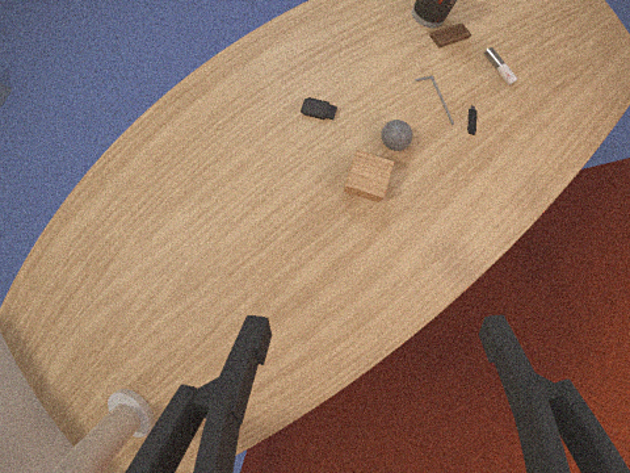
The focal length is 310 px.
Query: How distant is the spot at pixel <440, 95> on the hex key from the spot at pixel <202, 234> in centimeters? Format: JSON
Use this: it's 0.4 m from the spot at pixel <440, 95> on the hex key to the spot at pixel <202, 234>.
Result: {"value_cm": 40}
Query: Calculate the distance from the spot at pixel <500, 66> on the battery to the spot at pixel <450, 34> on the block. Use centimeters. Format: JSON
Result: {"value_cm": 9.8}
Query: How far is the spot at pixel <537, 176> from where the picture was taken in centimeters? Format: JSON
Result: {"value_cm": 39.9}
